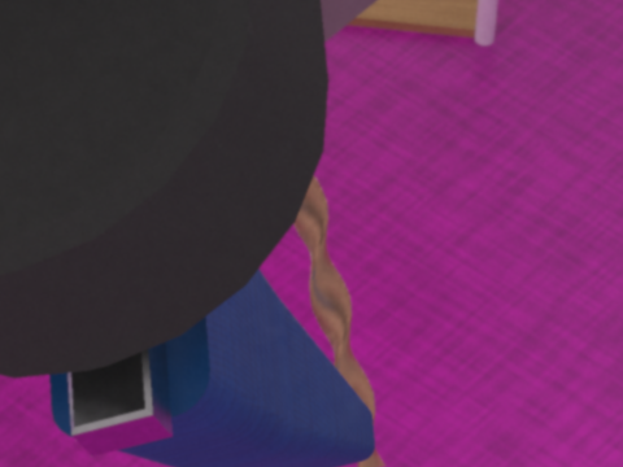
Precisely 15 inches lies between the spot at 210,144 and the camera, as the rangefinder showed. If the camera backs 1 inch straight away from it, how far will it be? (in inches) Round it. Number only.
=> 16
